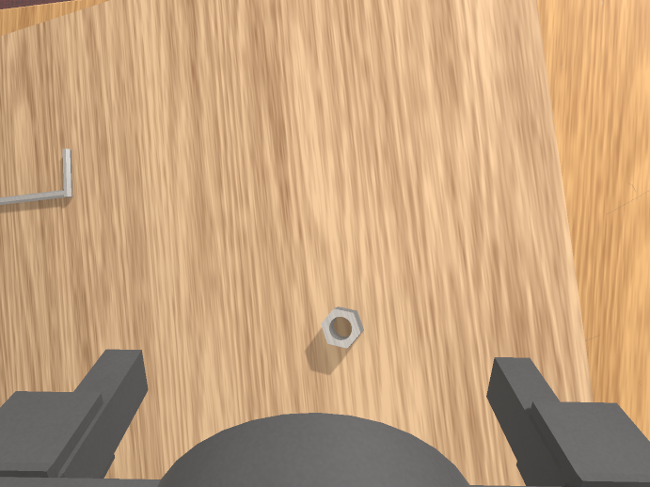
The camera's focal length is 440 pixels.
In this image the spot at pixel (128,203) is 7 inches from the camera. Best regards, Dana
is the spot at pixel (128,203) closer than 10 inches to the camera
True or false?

true

